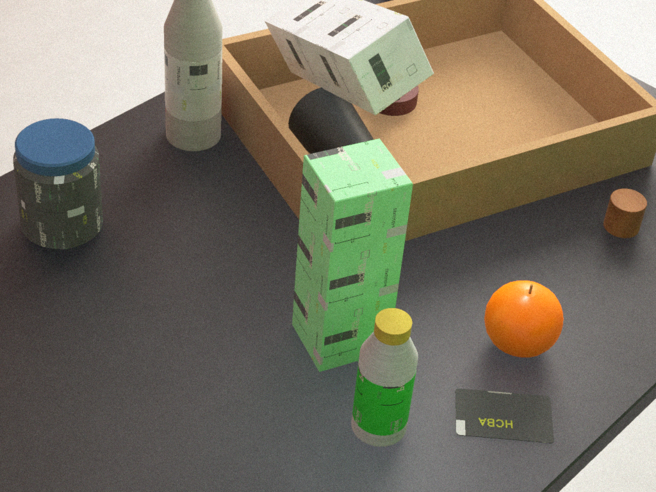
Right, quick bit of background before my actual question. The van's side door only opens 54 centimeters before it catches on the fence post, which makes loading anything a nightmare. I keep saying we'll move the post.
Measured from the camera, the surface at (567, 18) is 290.7 centimeters away.
